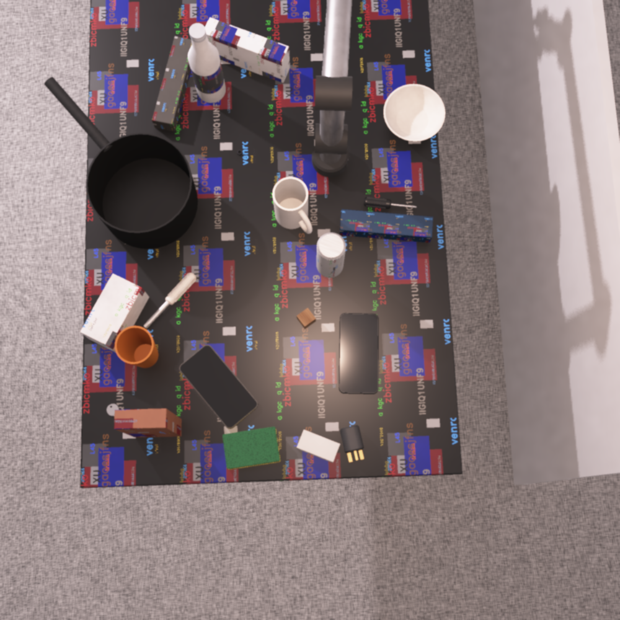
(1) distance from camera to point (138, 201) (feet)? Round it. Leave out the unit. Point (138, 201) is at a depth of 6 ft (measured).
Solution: 6
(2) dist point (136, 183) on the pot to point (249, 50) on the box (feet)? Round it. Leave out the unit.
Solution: 1
